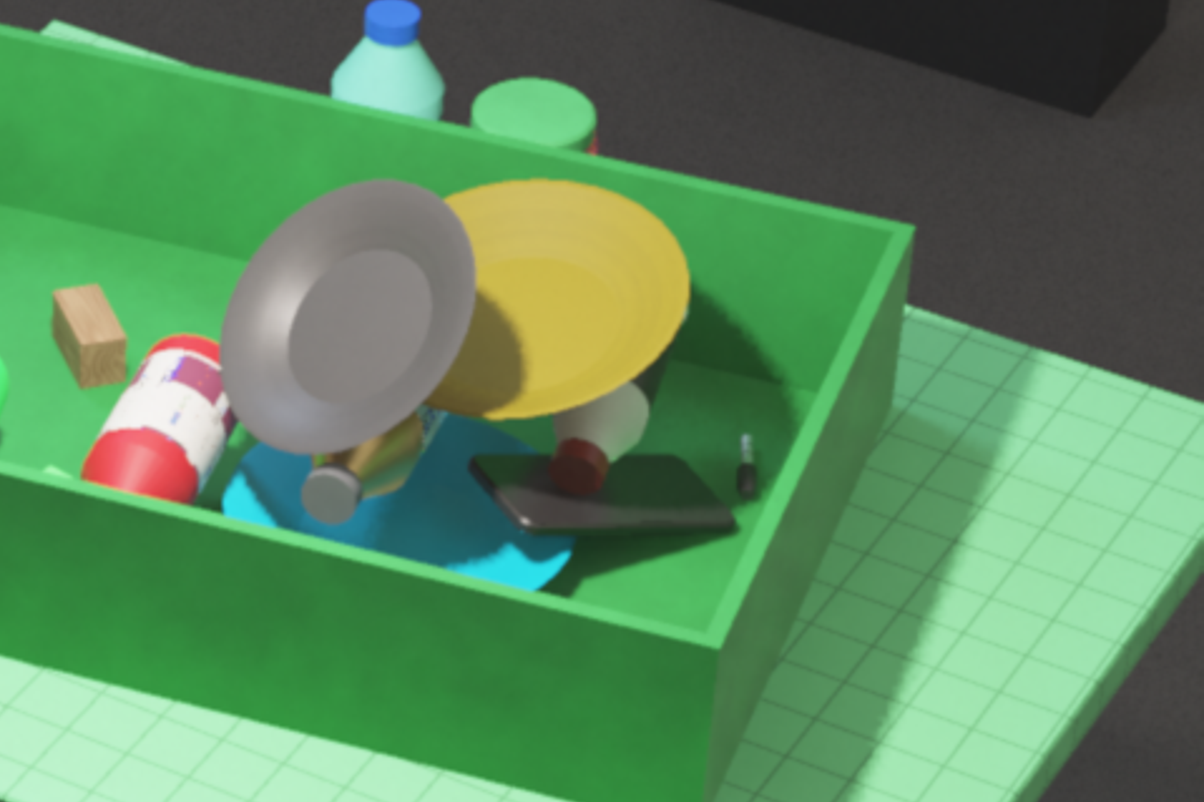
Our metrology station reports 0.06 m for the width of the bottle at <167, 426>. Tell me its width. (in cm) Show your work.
True size ≈ 6.0 cm (your figure)
There's nothing to calculate: the width is 6.0 cm.
